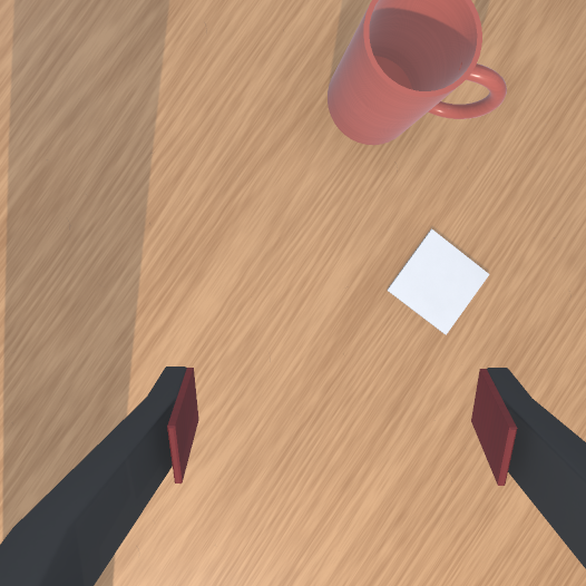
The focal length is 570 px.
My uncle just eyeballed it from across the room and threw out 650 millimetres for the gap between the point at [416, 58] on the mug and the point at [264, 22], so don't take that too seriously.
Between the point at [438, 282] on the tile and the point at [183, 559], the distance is 277 millimetres.
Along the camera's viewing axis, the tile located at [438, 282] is 424 millimetres out.
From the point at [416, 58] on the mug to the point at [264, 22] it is 111 millimetres.
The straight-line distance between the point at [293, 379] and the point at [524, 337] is 182 millimetres.
